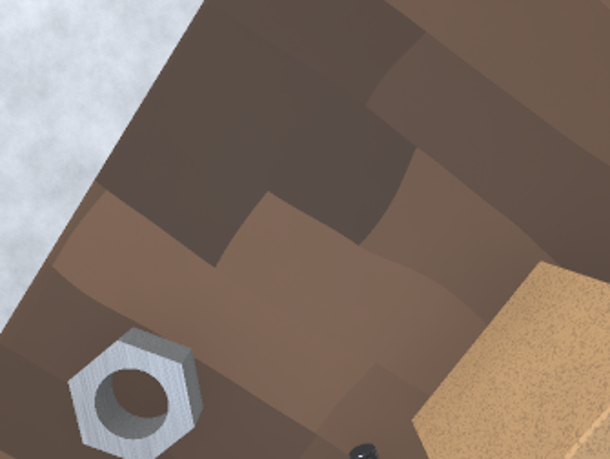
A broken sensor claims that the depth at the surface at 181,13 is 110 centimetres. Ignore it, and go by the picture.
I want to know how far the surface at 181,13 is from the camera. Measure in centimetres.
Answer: I'd say 96.4 centimetres.
